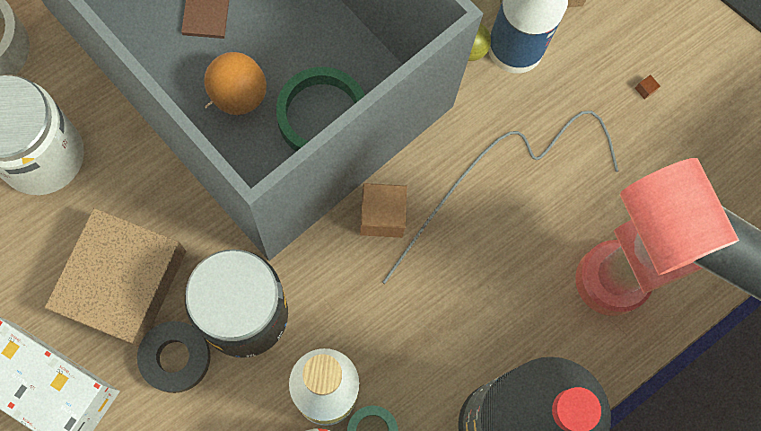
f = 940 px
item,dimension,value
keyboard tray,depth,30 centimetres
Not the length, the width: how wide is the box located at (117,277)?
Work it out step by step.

Distance from the camera: about 92.1 cm
Edge pixels: (70, 256), (163, 299)
Span in the image = sqrt((163 - 70)^2 + (299 - 256)^2) = 102 px
True span = distance from the camera * span in the image / focal length = 92.1 * 102 / 940 = 10.0 cm
